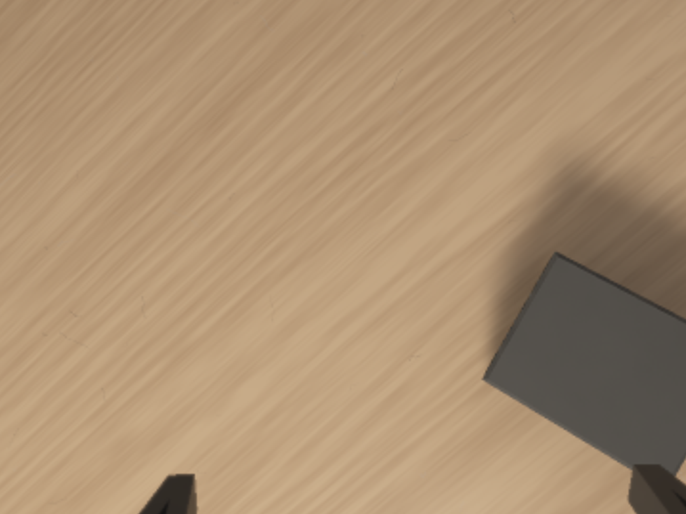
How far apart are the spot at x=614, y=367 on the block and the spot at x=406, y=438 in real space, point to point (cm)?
8.7 cm.
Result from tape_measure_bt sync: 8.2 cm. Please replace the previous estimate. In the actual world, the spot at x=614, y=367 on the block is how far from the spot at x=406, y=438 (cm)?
8.2 cm.
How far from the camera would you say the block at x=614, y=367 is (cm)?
21.3 cm.
